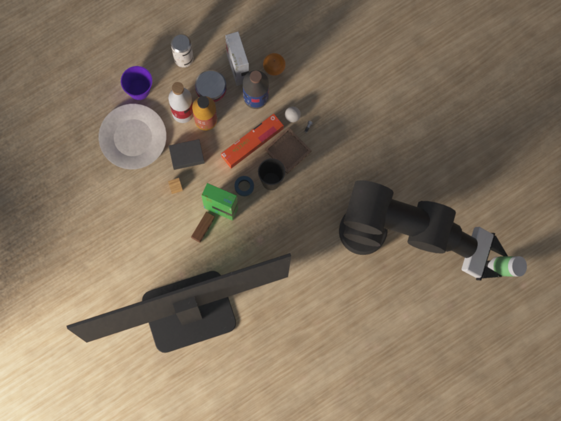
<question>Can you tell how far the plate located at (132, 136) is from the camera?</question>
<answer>around 3.42 m</answer>
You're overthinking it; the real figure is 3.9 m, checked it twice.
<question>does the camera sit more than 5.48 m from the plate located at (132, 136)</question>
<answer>no</answer>
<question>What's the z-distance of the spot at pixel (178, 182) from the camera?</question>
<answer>around 3.84 m</answer>
